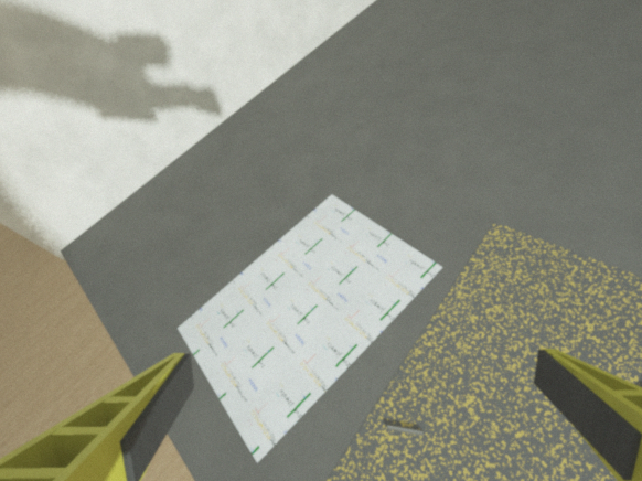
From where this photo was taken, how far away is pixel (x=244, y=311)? 452mm.
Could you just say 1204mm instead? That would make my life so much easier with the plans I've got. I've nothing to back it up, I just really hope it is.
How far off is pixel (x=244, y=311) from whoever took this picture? 452mm.
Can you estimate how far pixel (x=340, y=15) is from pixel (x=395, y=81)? 330mm.
